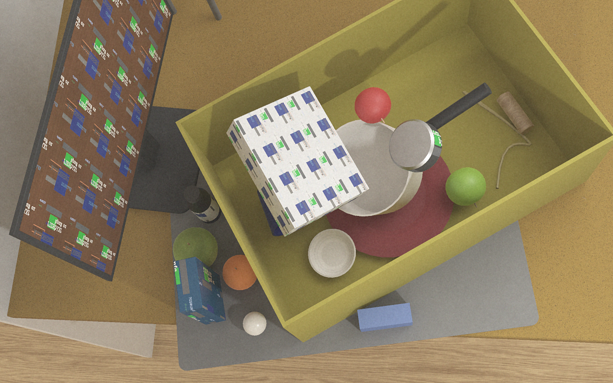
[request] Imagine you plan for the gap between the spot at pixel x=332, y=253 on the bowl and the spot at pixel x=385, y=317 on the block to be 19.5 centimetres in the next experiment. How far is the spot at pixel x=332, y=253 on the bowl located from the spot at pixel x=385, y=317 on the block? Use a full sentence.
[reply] Measured point to point, the spot at pixel x=332, y=253 on the bowl and the spot at pixel x=385, y=317 on the block are 16.1 centimetres apart.
